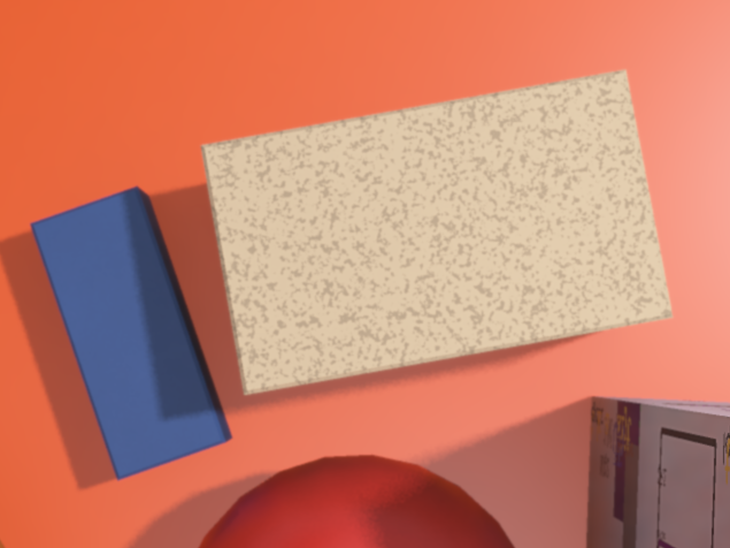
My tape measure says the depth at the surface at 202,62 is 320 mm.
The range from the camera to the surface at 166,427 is 297 mm.
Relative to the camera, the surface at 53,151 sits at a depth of 319 mm.
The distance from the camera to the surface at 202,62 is 320 mm.
